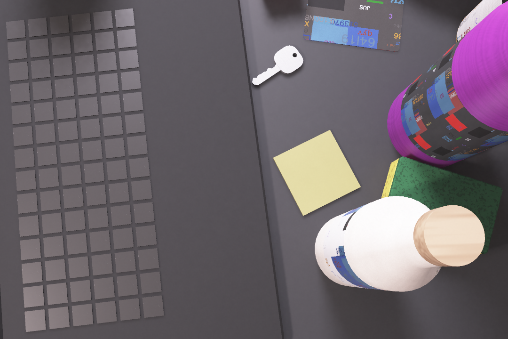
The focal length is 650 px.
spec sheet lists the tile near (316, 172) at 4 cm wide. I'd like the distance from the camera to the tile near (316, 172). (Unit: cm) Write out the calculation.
Actual span ≈ 4.0 cm (from the question)
Opposite edges: (288, 186), (345, 158)
Apparent span = √((345 - 288)² + (186 - 158)²) = 64 px
Distance from the camera = focal length · actual span / apparent span = 650 · 4.0 / 64 = 40.6 cm
